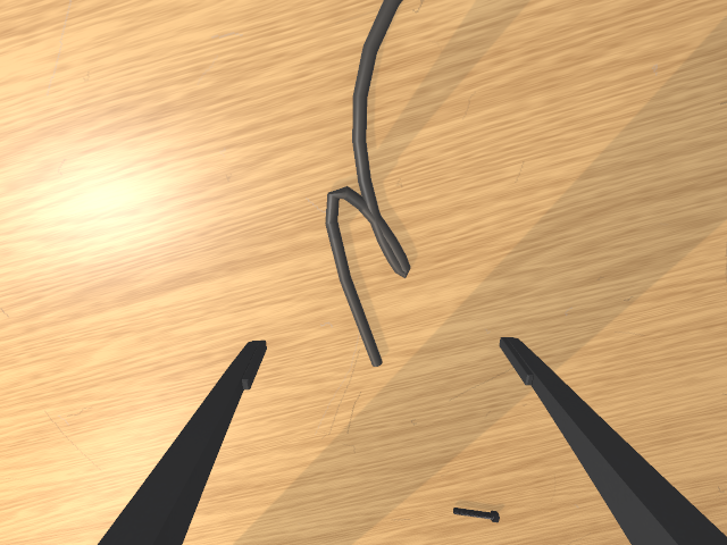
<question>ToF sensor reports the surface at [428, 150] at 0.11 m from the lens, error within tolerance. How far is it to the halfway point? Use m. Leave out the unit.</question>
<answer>0.055</answer>
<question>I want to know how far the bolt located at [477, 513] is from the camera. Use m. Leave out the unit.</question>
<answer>0.162</answer>
